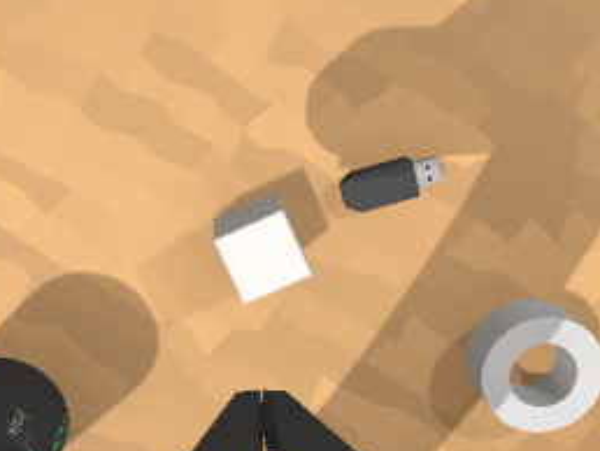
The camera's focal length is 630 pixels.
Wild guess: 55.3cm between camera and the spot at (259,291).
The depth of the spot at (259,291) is 27.4cm.
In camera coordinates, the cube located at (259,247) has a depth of 26.8cm.
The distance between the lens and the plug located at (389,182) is 29cm.
